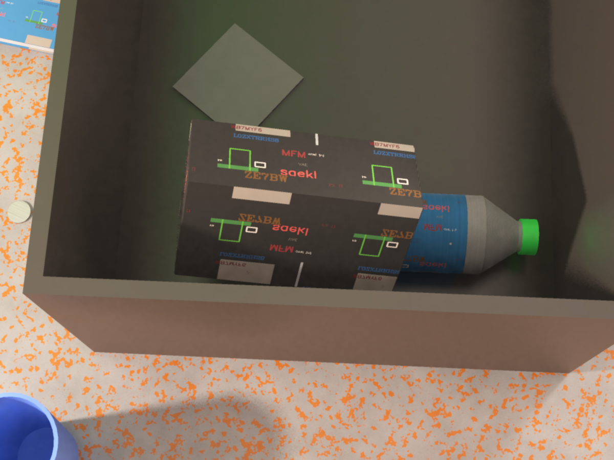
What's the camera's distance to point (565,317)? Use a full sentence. Seen from the camera, point (565,317) lies at a depth of 65.2 centimetres.
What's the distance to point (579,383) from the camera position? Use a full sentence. The z-distance from the camera to point (579,383) is 85.7 centimetres.
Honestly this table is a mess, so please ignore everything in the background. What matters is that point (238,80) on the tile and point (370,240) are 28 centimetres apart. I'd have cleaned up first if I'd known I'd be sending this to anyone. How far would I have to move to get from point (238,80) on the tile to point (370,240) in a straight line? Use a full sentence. The Euclidean distance from point (238,80) on the tile to point (370,240) measures 28 centimetres.
